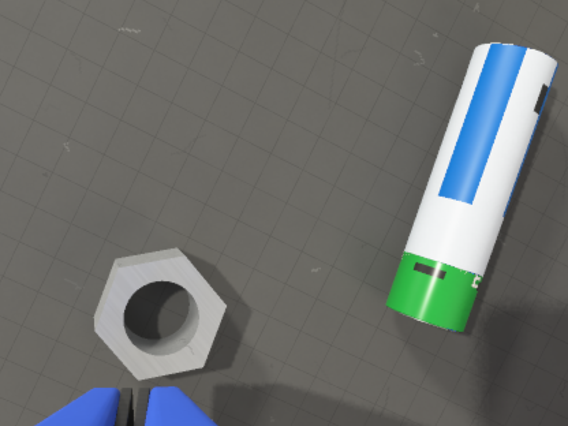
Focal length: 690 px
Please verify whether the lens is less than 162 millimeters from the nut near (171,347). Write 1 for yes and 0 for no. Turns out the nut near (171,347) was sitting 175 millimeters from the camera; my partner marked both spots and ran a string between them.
0
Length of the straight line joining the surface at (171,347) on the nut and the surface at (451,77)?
108 millimeters
